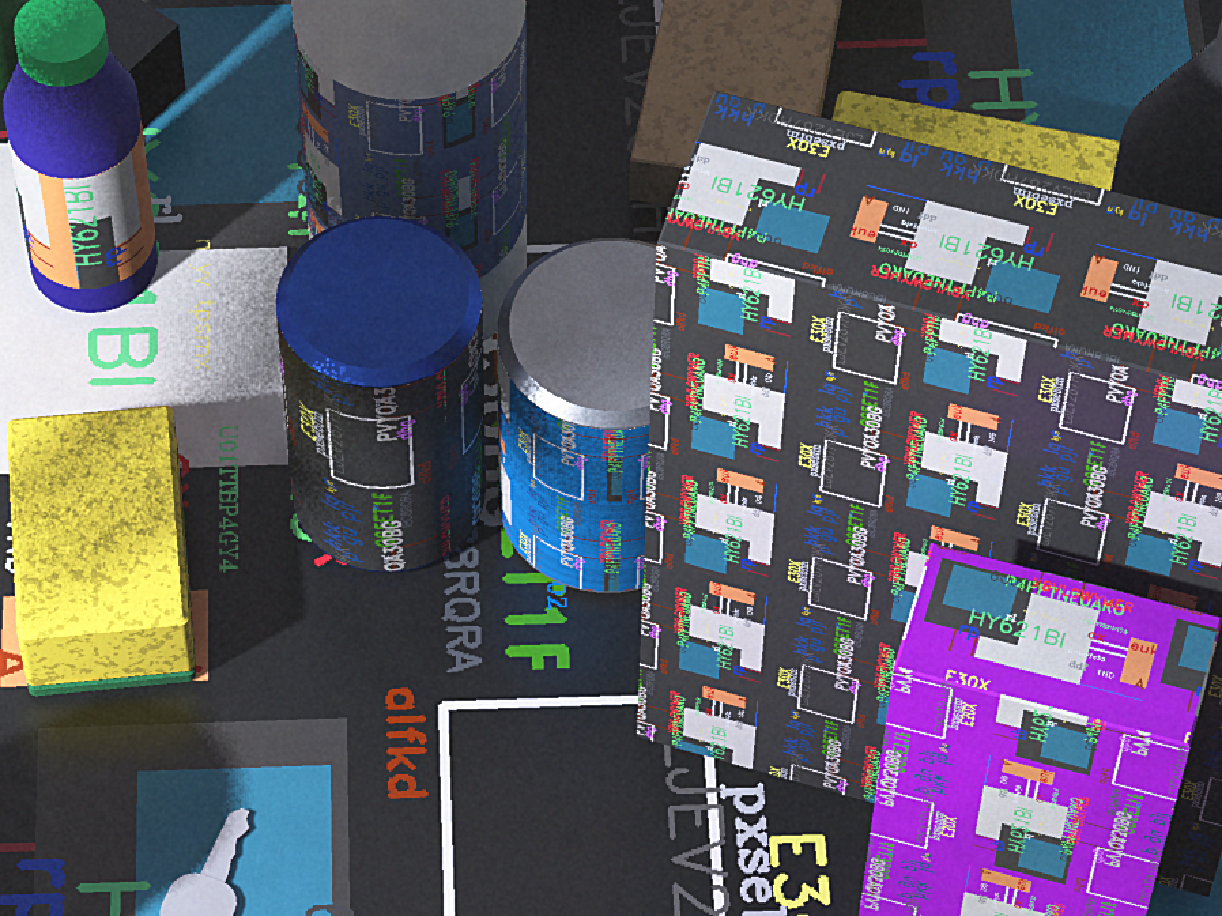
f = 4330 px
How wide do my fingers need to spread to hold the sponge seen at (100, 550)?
Probably around 6 cm.
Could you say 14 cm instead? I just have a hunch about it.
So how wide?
It measures about 6 cm.
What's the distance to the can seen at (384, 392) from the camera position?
About 137 cm.
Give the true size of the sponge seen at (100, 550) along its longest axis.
I'd put the sponge seen at (100, 550) at 9 cm.
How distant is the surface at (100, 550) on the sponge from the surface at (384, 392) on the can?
About 12 cm, straight-line.
